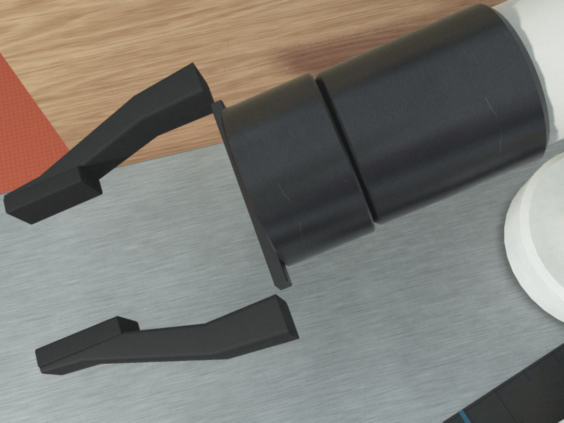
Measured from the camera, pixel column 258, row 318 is 258 mm away.
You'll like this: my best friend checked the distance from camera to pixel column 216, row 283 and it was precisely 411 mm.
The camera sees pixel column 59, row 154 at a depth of 1200 mm.
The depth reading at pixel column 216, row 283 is 411 mm.
